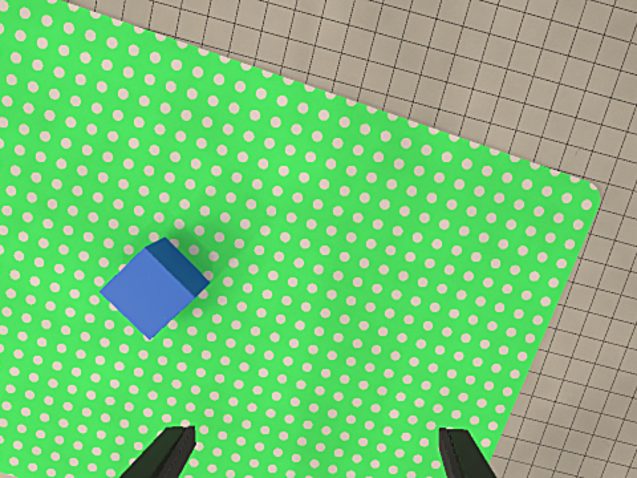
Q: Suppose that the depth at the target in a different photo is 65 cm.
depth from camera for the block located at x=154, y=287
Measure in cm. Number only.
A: 29.9
